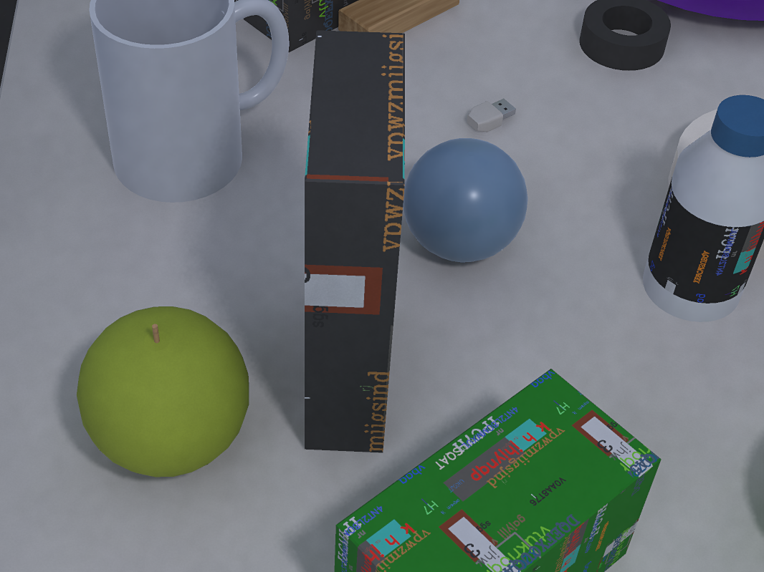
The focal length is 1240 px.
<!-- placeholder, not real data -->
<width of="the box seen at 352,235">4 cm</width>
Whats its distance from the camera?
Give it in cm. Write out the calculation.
Physical span ≈ 3.7 cm
Endpoints: (305, 240), (399, 243)
Span in pixels = sqrt((399 - 305)^2 + (243 - 240)^2) = 94 px
Distance from the camera = focal length * physical span / span in pixels = 1240 * 3.7 / 94 = 48.8 cm
